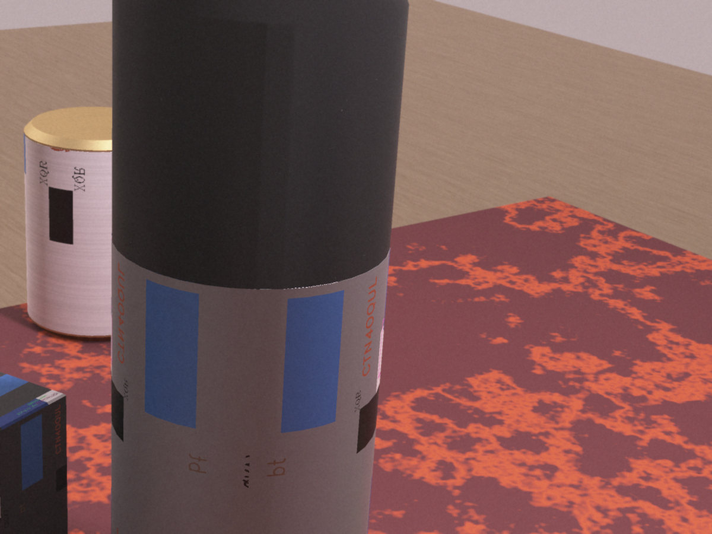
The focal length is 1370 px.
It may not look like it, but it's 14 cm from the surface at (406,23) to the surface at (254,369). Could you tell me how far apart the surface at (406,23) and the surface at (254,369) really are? 14 cm
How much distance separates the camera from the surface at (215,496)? 52.6 cm
